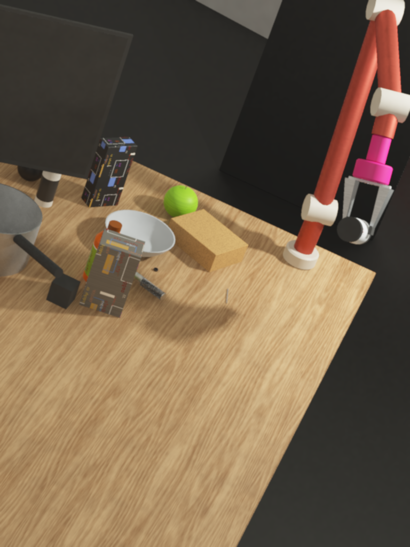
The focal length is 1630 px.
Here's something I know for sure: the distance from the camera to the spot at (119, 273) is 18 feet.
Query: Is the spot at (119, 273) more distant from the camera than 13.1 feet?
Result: yep
